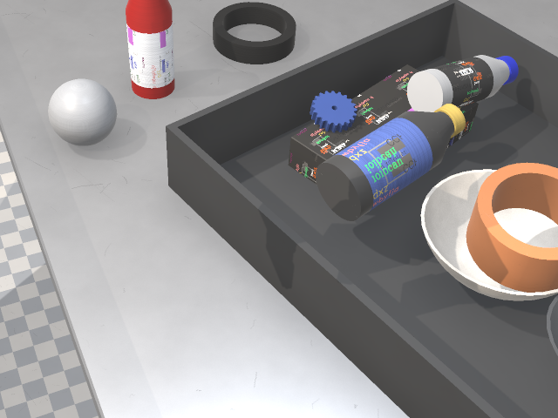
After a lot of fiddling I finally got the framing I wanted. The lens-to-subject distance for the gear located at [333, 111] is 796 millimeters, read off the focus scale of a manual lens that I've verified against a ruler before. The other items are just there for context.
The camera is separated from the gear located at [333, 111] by 796 millimeters.
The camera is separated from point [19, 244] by 1895 millimeters.
